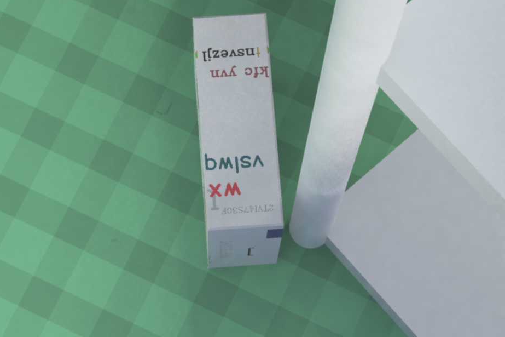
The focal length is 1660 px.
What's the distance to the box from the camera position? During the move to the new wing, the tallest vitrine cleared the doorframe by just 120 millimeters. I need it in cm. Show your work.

Physical size ≈ 2.8 cm
Endpoints: (200, 142), (275, 137)
Apparent size = √((275 − 200)² + (142 − 137)²) = 75 px
Distance from the camera = focal length × physical size ÷ apparent size = 1660 × 2.8 ÷ 75 = 62.0 cm
